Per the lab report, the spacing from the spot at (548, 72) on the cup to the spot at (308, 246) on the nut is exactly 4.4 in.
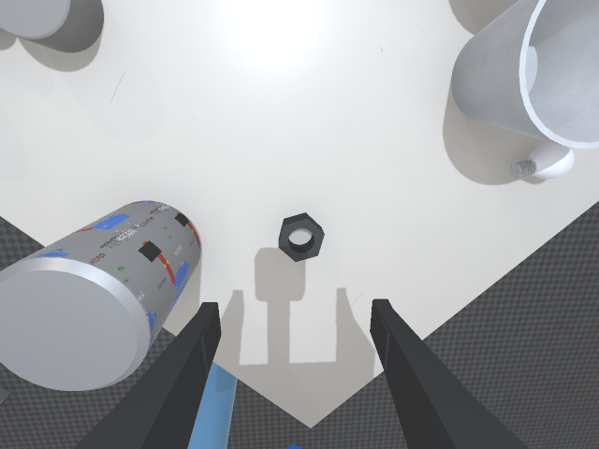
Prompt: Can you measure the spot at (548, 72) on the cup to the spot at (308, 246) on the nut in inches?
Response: 4.4 in

